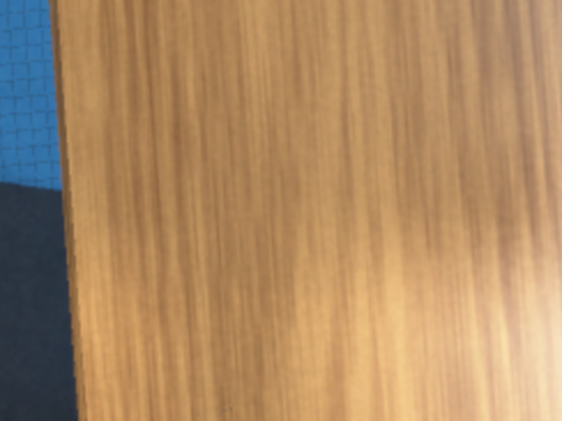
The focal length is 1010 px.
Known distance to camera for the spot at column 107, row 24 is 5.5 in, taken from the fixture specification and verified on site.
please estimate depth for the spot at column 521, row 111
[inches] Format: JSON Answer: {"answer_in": 5}
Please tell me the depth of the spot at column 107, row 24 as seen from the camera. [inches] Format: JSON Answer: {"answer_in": 5.5}
